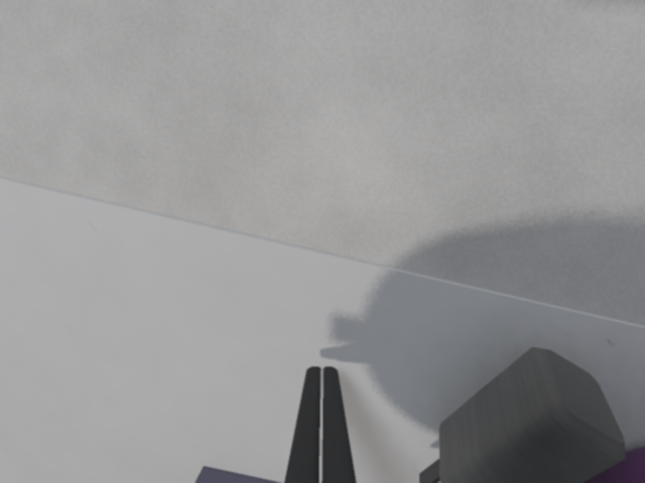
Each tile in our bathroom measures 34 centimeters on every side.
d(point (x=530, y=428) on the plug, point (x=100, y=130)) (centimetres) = 14
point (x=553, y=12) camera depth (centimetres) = 8
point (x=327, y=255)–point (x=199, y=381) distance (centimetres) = 8
